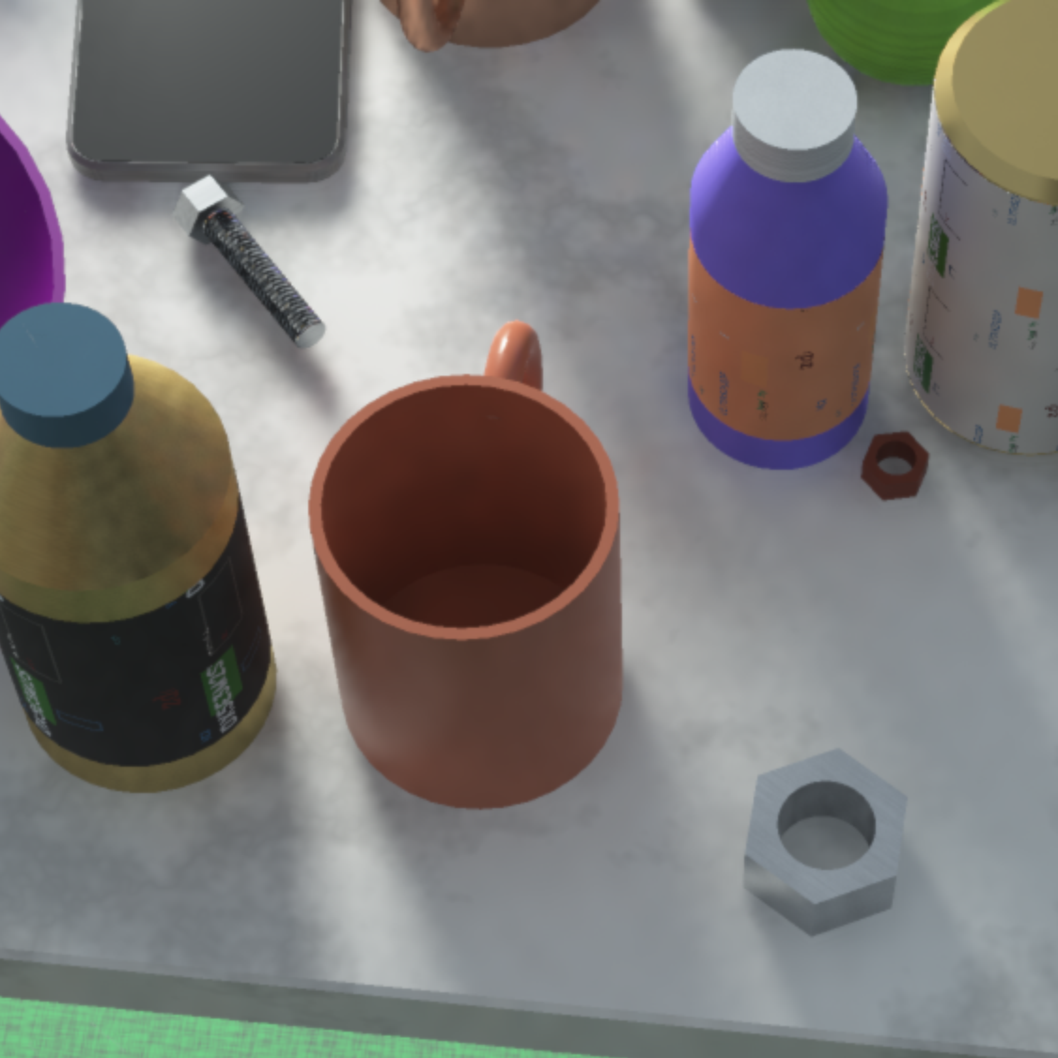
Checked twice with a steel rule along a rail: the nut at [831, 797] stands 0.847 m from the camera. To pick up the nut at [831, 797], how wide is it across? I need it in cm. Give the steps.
Depth = 84.7 cm (from the question)
Endpoints: (748, 831), (898, 852)
Apparent size = sqrt((898 - 748)^2 + (852 - 831)^2) = 151 px
Focal length ≈ 3370 px
Real size = depth * apparent size / focal length = 84.7 * 151 / 3370 = 3.8 cm
